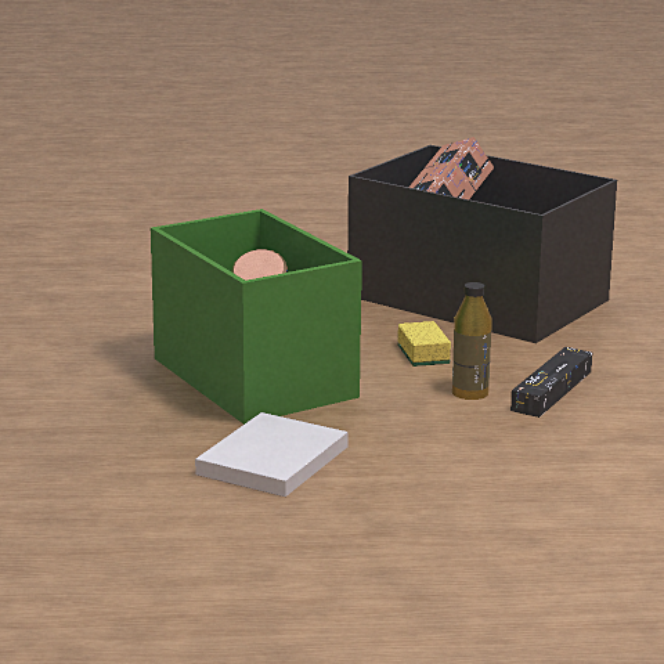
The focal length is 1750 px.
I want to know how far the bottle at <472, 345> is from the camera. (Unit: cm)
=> It's 263 cm away.
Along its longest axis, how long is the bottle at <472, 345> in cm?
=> around 18 cm
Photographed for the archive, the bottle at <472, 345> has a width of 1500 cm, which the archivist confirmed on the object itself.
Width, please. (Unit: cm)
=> Roughly 5 cm. The 1500 cm figure must have the wrong number or unit.
